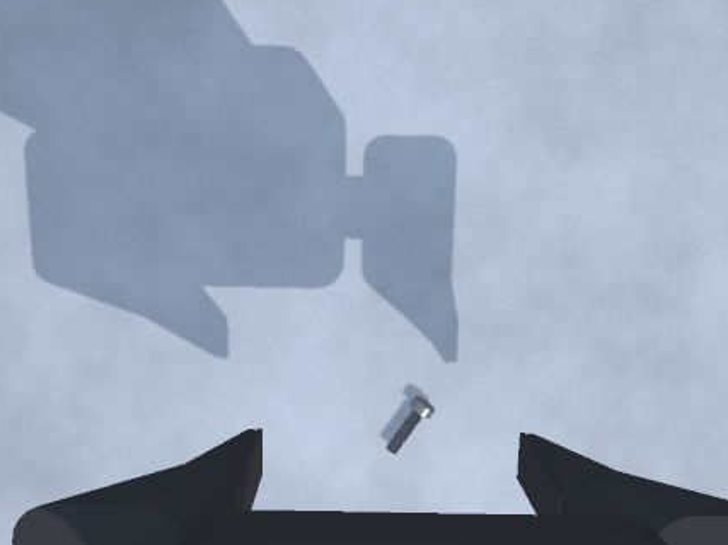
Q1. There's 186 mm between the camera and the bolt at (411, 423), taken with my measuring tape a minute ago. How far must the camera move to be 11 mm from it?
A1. 175 mm

